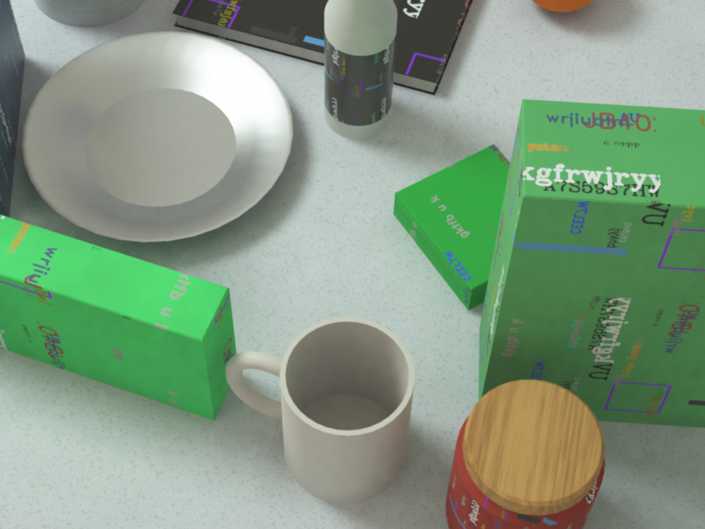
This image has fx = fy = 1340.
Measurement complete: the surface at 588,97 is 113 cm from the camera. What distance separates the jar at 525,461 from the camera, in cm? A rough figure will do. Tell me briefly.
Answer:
82 cm from the camera.
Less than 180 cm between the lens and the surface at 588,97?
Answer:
Yes.
